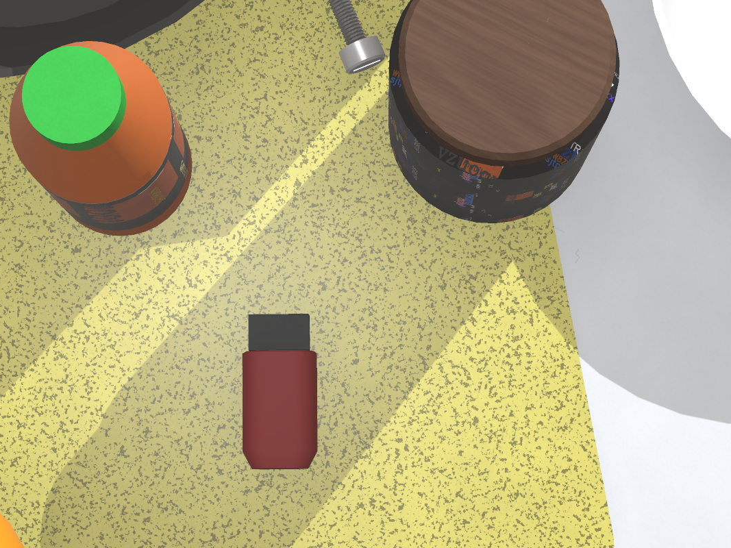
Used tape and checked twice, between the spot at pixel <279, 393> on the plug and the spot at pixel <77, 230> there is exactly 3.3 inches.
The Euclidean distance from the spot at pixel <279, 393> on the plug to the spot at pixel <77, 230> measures 3.3 inches.
